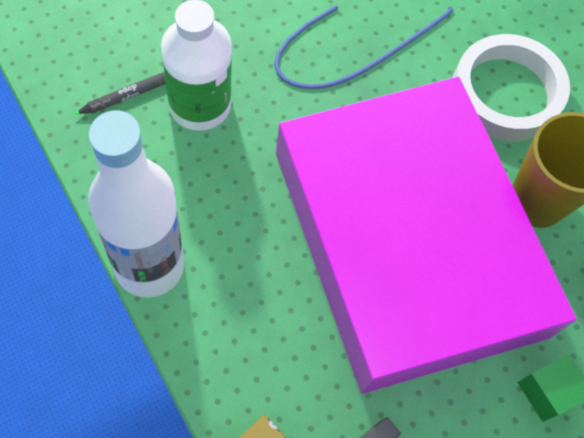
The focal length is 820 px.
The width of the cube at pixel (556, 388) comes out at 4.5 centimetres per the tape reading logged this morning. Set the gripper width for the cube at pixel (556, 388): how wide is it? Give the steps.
True size ≈ 4.5 cm (from the question)
Answer: 4.5 cm
